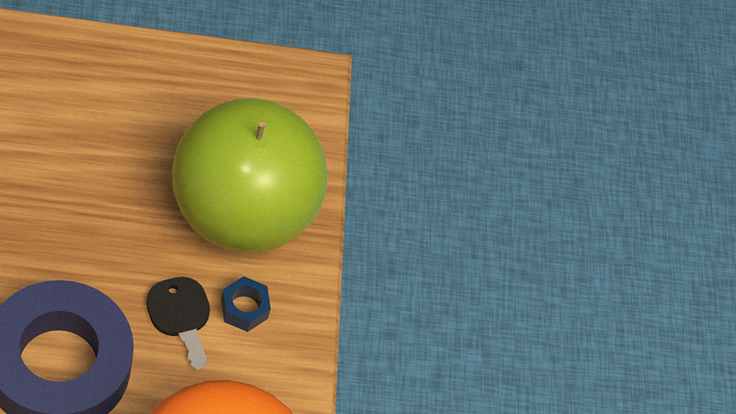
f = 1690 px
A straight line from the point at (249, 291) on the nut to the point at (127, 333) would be 2.4 inches long.
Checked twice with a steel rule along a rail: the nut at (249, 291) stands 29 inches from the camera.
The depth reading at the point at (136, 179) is 29.9 inches.
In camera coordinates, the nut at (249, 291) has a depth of 29 inches.
